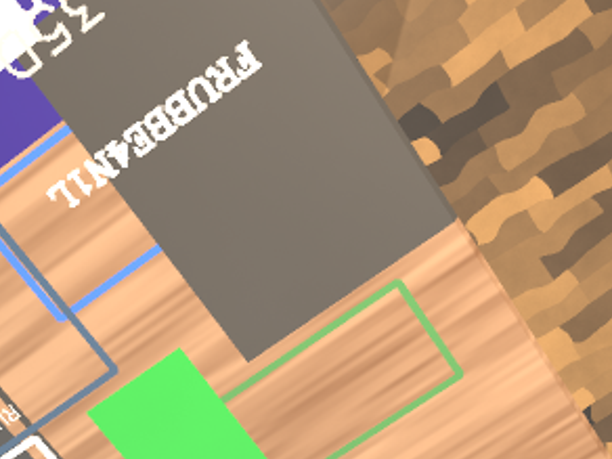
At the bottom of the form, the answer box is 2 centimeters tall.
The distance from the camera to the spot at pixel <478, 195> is 121.6 centimeters.
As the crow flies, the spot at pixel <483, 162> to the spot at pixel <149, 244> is 100.4 centimeters.
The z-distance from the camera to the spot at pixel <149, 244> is 24.5 centimeters.
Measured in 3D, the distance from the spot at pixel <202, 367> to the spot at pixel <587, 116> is 105.3 centimeters.
